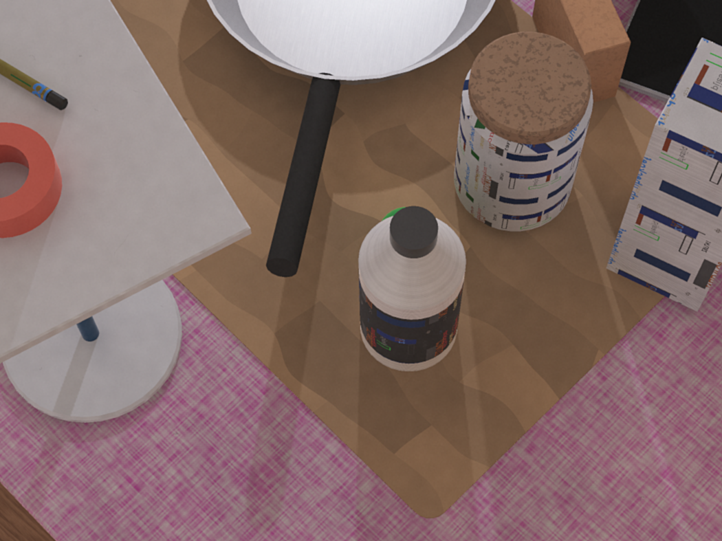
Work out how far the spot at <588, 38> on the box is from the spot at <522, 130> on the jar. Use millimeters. About 144 mm.
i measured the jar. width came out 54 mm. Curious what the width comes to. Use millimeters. You said it's 54 mm.
